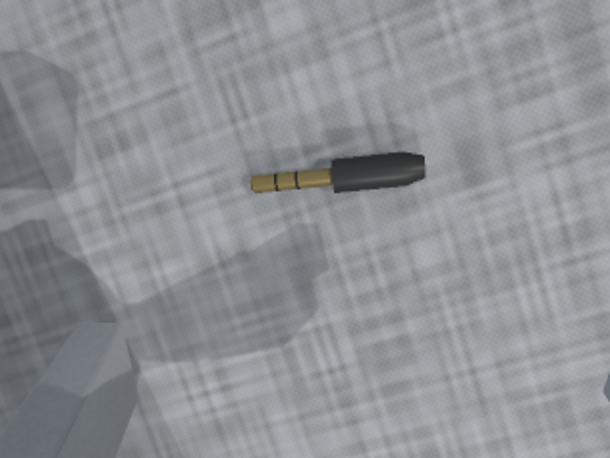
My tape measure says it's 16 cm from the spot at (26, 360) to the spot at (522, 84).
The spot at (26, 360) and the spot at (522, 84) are 16 cm apart.
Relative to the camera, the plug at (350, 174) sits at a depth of 14 cm.
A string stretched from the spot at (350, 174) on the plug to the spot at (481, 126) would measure 4 cm.
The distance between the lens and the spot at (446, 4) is 15 cm.
